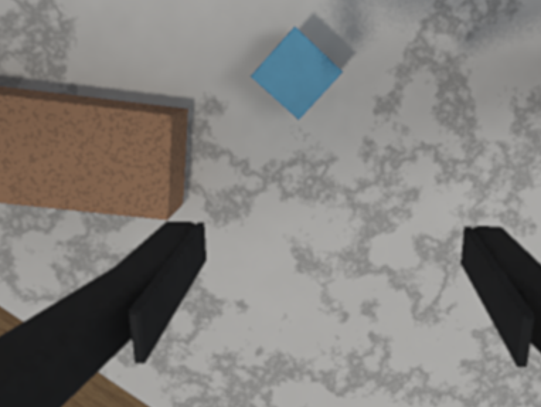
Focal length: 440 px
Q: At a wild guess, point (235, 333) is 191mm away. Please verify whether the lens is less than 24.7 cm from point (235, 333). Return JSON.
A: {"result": false}
